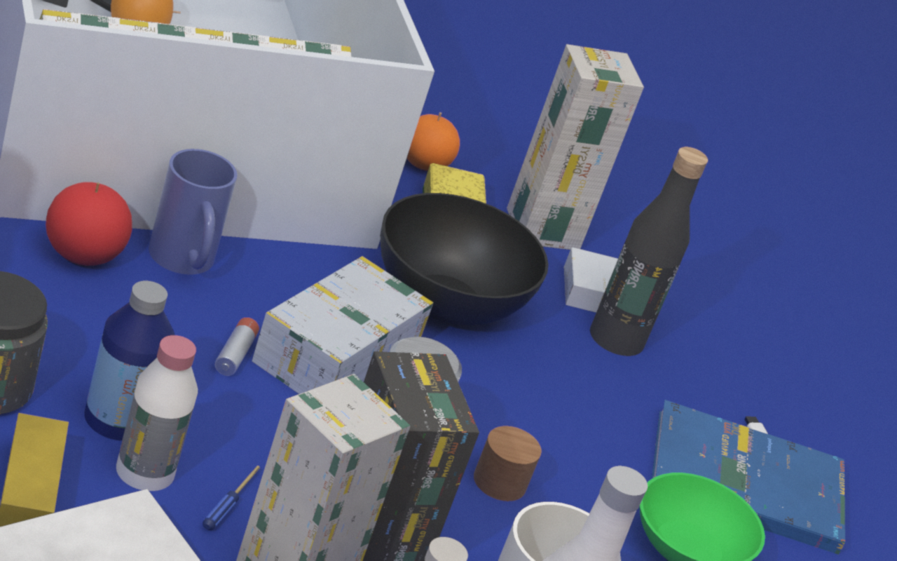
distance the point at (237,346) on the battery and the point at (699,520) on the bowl 0.46m.
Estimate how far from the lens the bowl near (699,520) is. 1.9m.
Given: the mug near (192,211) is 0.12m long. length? 0.12m.
